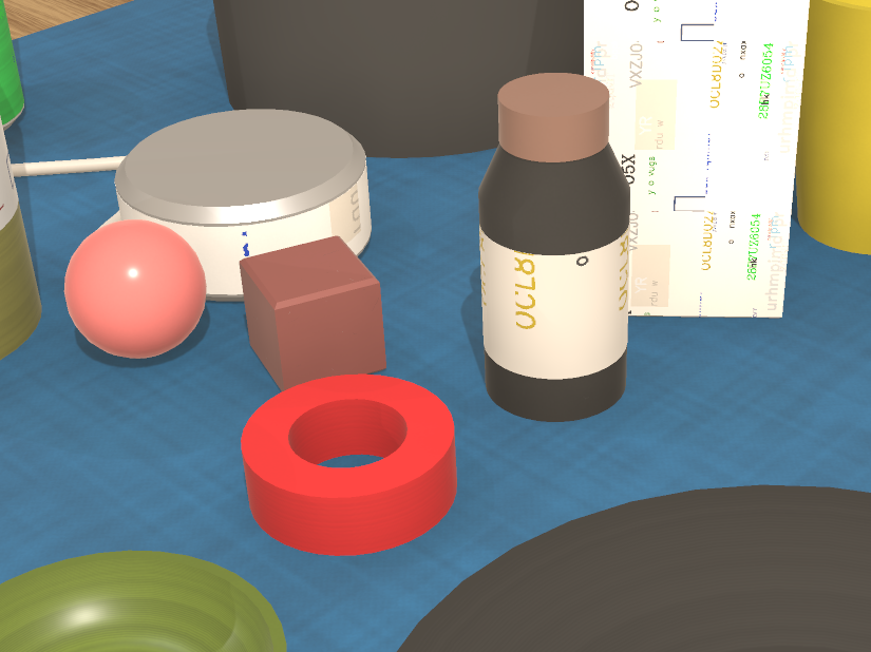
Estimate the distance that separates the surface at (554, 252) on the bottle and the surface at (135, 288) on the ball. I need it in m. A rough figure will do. 0.13 metres
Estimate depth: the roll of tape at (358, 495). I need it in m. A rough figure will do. 0.39 metres
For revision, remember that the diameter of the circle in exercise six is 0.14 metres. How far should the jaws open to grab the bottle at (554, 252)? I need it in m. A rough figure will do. 0.04 metres
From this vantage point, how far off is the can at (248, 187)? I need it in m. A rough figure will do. 0.51 metres
